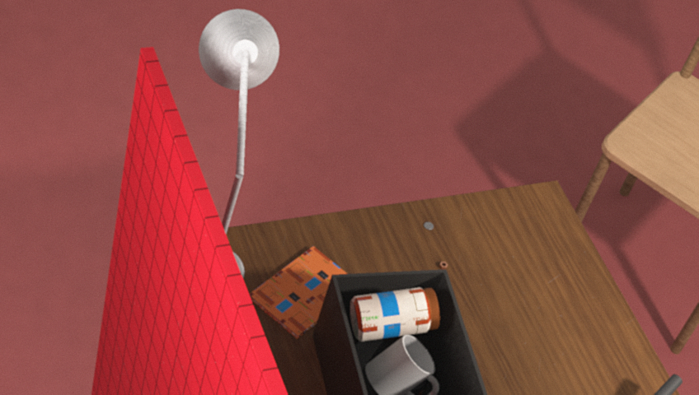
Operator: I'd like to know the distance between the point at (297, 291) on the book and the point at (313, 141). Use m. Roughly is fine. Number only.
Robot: 1.5
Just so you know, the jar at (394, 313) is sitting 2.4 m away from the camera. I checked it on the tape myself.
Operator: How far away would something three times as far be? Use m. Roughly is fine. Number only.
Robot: 7.2
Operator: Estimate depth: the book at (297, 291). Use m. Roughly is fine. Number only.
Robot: 2.6
